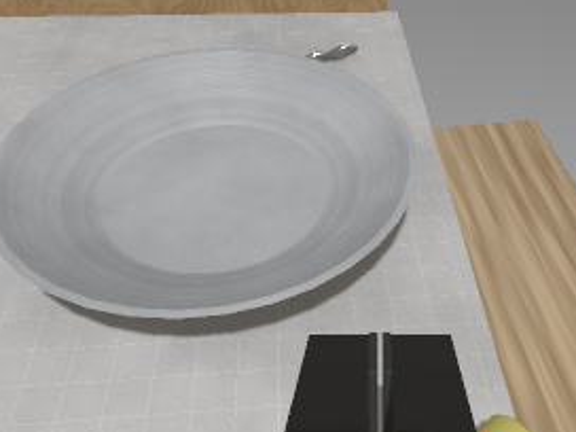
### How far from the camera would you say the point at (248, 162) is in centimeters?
27.3cm

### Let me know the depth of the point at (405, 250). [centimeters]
23.8cm

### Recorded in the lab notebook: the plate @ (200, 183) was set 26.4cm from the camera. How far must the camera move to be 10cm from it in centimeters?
16.4cm

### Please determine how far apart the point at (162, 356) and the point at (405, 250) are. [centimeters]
8.9cm

